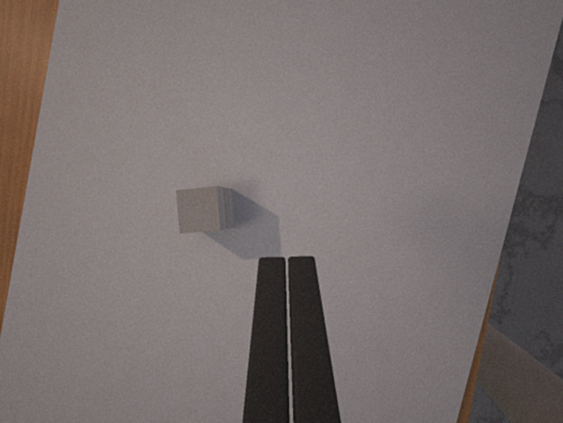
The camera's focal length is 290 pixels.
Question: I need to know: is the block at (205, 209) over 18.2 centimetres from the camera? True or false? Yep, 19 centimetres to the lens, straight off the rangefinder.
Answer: true

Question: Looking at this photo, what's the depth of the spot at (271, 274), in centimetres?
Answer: about 10.2 centimetres

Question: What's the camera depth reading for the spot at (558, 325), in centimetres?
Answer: about 87.2 centimetres

